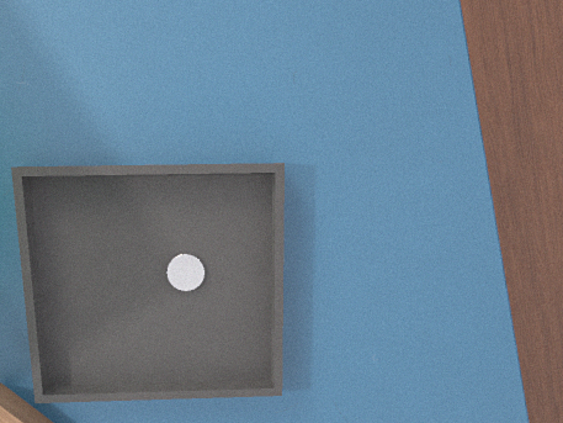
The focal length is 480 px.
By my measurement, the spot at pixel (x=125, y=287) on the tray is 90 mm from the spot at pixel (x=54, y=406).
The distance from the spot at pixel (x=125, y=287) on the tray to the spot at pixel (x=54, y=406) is 90 mm.
